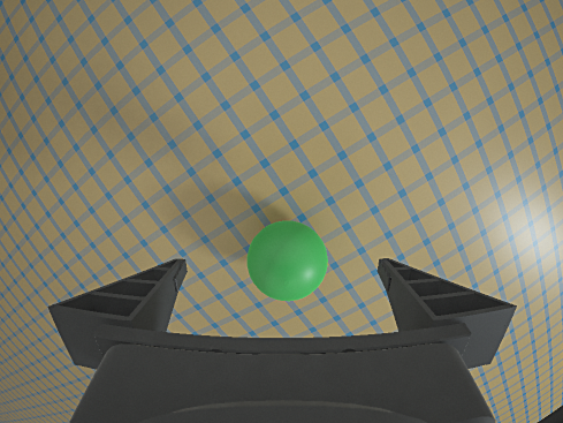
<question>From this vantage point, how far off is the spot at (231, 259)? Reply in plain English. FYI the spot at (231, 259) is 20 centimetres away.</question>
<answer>The depth of the spot at (231, 259) is 20 centimetres.</answer>
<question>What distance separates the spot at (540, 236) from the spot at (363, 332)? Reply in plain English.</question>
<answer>The direct distance between the spot at (540, 236) and the spot at (363, 332) works out to 14.9 centimetres.</answer>
